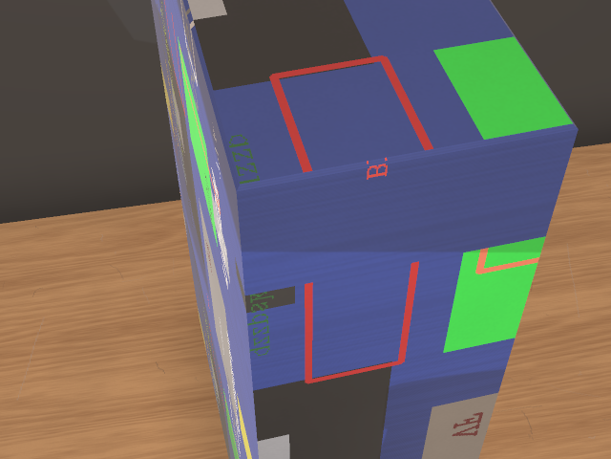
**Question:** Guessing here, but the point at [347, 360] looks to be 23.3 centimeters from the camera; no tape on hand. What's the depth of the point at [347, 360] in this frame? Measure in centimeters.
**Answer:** 19 centimeters

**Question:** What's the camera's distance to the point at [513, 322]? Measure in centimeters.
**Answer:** 19.6 centimeters

